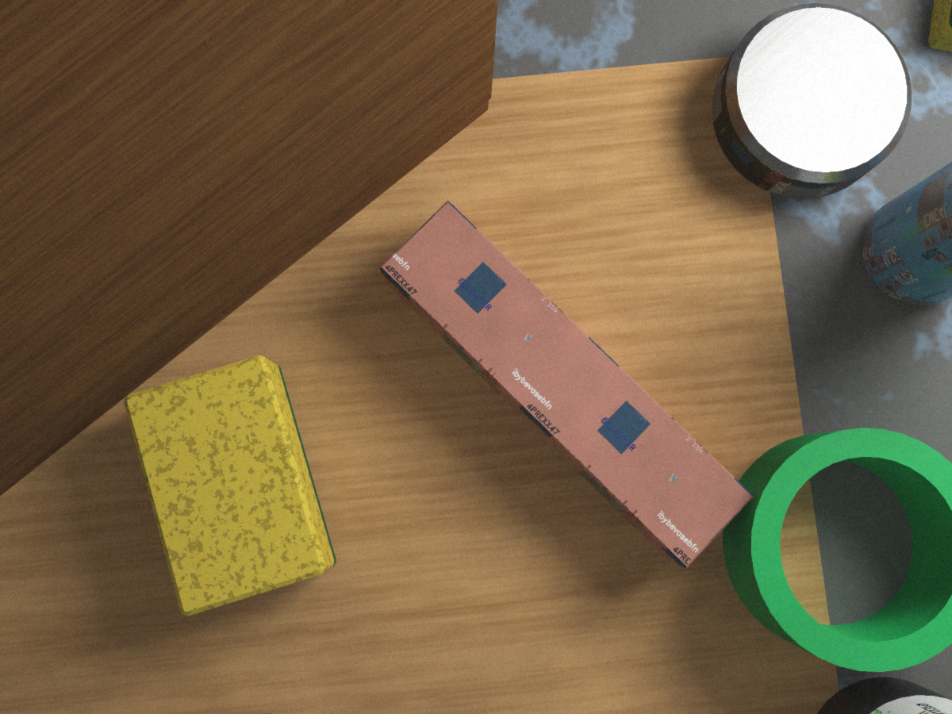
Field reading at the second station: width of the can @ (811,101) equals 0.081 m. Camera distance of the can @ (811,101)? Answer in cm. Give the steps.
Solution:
Physical span = 8.1 cm (as stated)
Edge pixels: (739, 172), (881, 30)
Span in the image = √((881 − 739)² + (172 − 30)²) = 201 px
Focal length ≈ 1030 px
Distance from the camera = focal length × physical span / span in the image = 1030 × 8.1 / 201 = 41.5 cm
